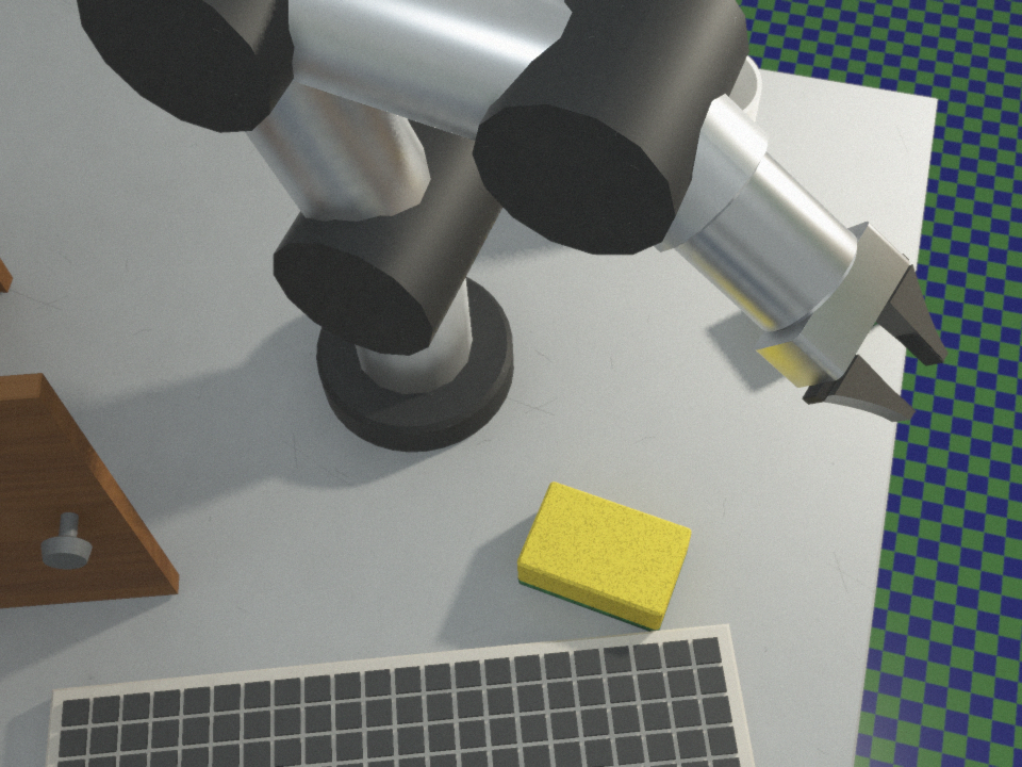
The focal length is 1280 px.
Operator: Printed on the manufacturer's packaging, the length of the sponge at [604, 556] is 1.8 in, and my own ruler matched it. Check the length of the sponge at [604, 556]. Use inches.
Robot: 1.8 in
